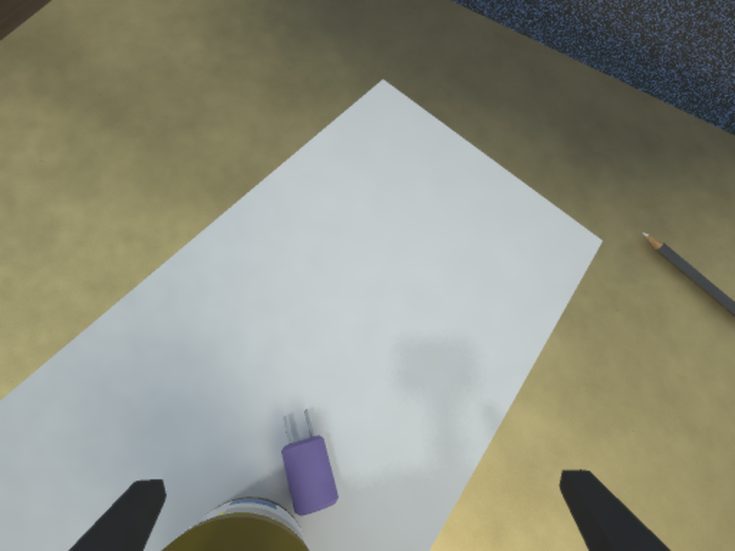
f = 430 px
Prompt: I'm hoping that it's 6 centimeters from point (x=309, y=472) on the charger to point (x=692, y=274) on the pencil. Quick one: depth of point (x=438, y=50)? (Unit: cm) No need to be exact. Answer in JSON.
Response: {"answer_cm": 43}

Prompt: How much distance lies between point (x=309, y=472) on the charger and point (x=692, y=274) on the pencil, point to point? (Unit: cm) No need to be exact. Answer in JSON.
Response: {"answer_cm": 36}

